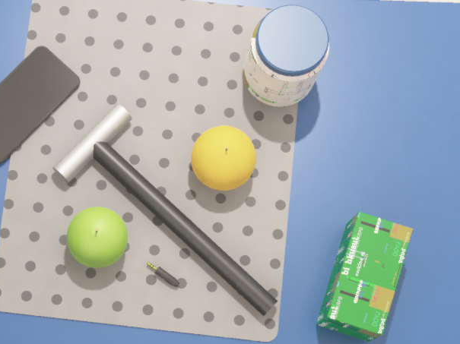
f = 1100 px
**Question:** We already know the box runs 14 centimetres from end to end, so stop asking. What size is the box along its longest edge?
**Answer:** 14 centimetres

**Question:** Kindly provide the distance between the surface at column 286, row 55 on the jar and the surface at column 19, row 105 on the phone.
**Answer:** ~33 centimetres

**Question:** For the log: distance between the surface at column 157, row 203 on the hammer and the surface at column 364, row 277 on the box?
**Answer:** ~26 centimetres

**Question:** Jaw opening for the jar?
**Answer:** ~9 centimetres

